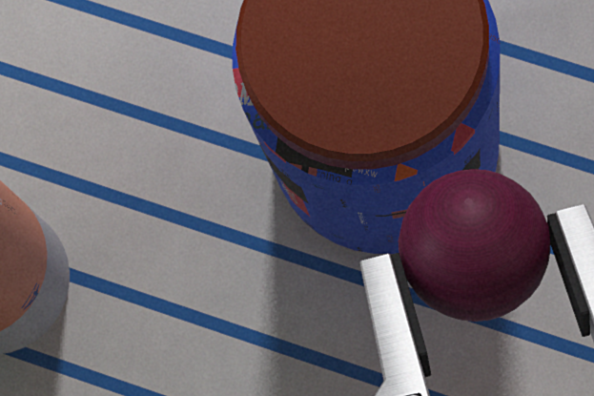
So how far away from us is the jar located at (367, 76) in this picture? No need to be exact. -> Around 0.62m.
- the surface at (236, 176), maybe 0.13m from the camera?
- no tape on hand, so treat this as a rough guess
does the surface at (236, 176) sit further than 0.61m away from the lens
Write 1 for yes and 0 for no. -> 1
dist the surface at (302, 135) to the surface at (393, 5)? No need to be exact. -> Close to 0.05m.
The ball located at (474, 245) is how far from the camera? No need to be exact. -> Looks like 0.53m.
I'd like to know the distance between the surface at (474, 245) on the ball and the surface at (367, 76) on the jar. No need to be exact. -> The distance is about 0.11m.
